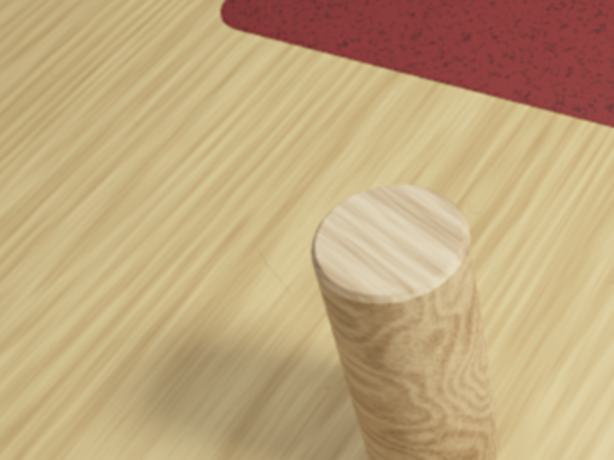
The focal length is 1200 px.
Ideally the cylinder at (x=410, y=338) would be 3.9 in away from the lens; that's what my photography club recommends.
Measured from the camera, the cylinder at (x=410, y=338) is 9.8 in away.
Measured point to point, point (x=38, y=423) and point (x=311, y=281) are 3.4 in apart.
